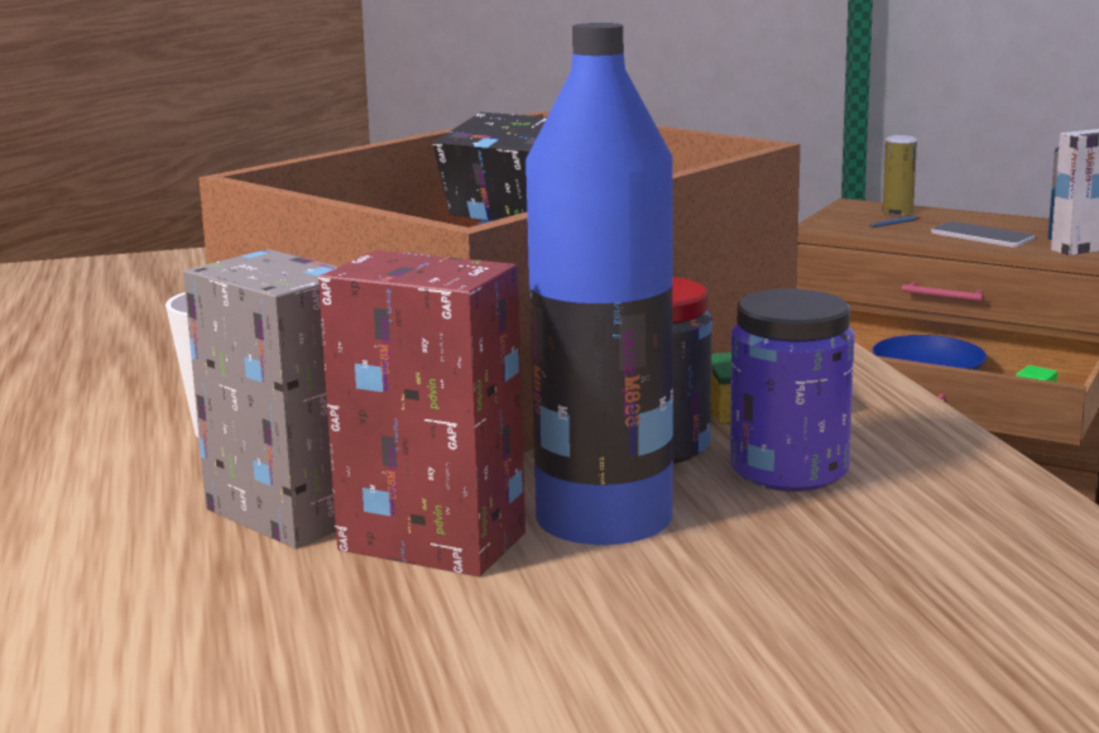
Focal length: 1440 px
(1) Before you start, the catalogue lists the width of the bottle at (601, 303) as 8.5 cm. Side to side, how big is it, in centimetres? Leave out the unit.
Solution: 8.5
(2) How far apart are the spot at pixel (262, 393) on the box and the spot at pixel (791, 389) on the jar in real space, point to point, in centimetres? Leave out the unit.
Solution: 33.2
